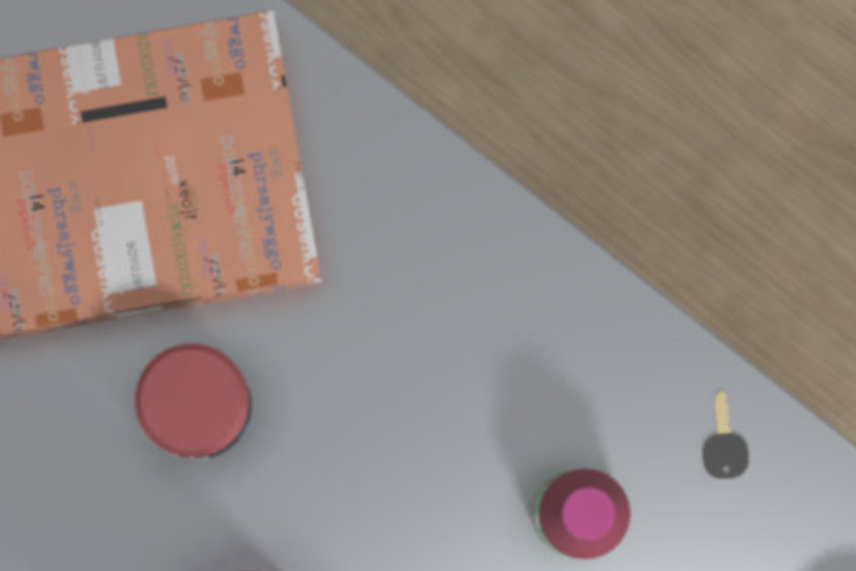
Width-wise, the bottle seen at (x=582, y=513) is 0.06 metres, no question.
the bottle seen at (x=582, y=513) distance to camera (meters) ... 2.59
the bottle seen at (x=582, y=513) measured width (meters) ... 0.06
